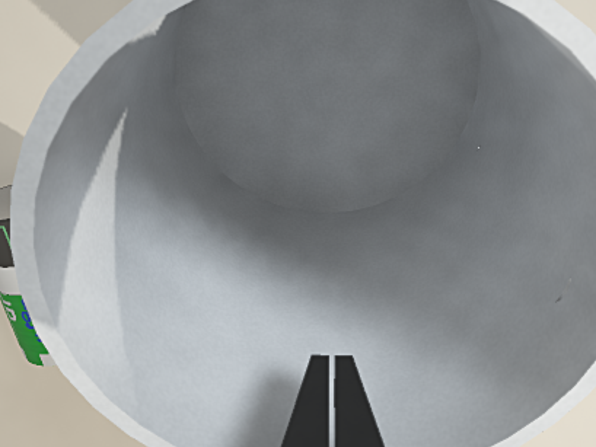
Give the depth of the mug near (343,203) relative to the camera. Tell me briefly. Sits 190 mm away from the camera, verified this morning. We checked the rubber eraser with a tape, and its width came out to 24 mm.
The scene depth at the mug near (343,203) is 190 mm.

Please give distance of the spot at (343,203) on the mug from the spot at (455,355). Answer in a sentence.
The direct distance between the spot at (343,203) on the mug and the spot at (455,355) works out to 76 mm.

